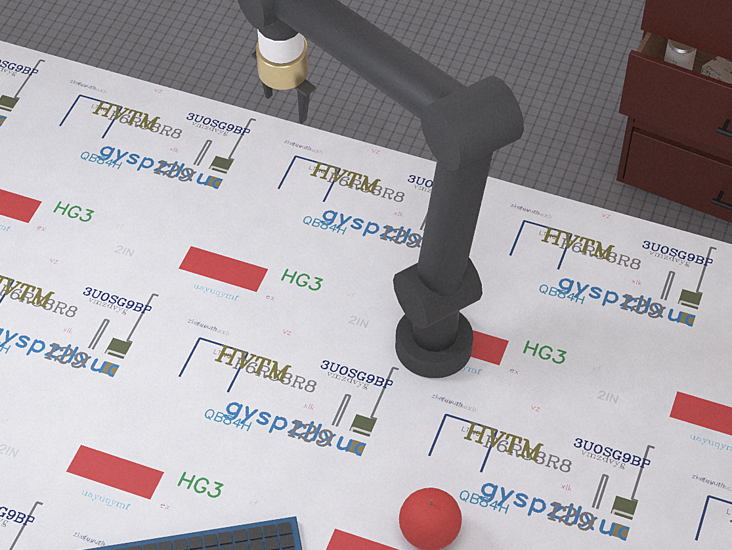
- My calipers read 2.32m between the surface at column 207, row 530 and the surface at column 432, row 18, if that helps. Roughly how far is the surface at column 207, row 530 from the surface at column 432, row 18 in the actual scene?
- Straight line: 2.32m.
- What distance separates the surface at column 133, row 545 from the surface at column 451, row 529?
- It comes to 0.49m.
